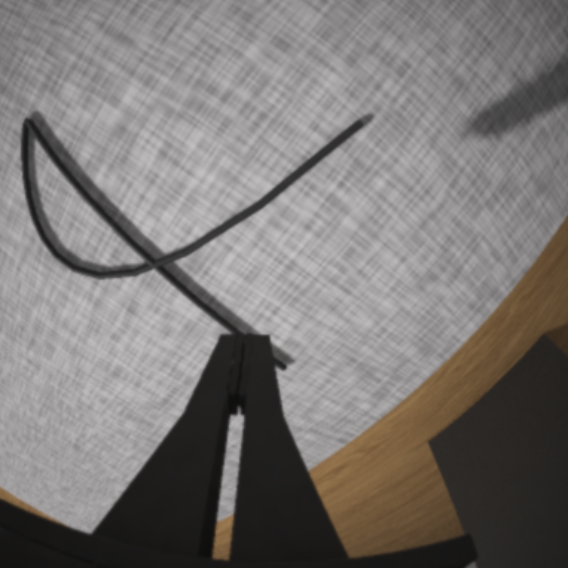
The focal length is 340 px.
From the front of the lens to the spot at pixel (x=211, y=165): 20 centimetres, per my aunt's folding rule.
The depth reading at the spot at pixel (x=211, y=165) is 20 centimetres.
